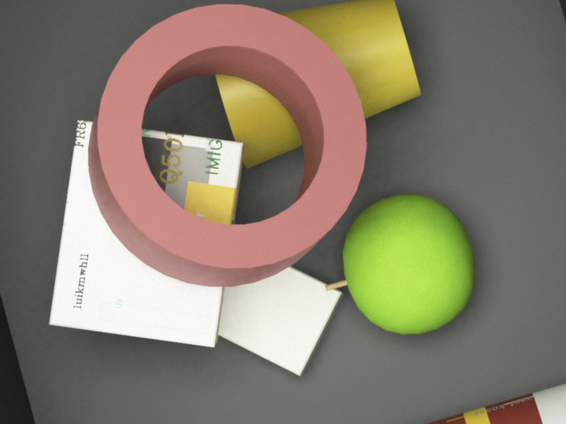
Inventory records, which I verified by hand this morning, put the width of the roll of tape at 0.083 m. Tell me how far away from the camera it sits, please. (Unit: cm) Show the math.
Actual size = 8.3 cm (from the question)
Endpoints: (101, 100), (355, 193)
Apparent size = sqrt((355 - 101)^2 + (193 - 100)^2) = 270 px
Focal length: about 2290 px
Depth = focal length * actual size / apparent size = 2290 * 8.3 / 270 = 70.4 cm
